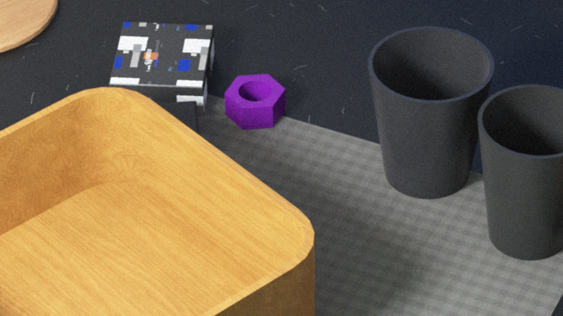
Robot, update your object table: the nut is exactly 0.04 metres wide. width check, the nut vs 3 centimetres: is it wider yes
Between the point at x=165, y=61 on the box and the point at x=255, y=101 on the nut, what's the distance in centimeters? 7
